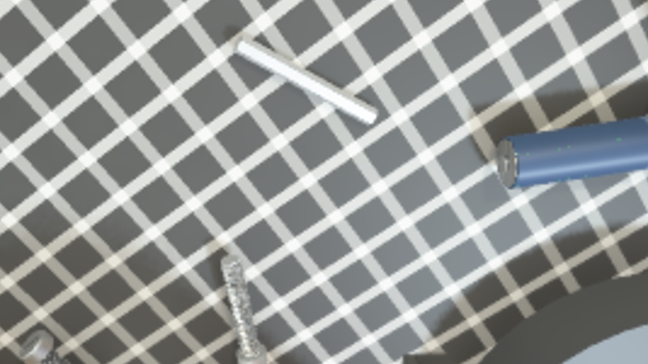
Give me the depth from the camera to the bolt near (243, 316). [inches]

9.4

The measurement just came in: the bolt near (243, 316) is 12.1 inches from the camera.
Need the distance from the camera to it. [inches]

12.1

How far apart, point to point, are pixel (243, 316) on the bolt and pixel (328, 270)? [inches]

1.5

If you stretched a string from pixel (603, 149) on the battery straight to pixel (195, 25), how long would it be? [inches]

5.6

